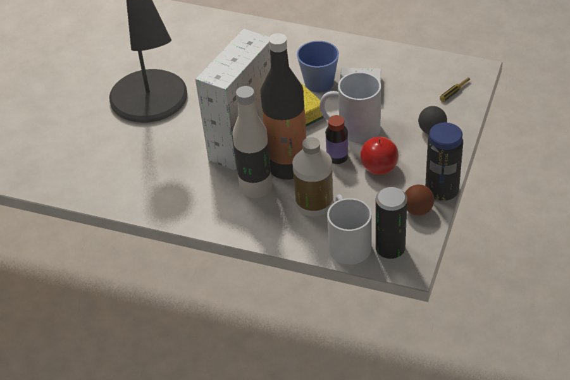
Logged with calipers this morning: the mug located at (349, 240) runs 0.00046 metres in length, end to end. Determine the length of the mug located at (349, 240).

About 0.11 metres, going by the photo. Is 0.00046 metres a typo?

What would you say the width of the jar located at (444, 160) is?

around 0.06 metres

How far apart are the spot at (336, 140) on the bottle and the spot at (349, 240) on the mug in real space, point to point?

around 0.25 metres

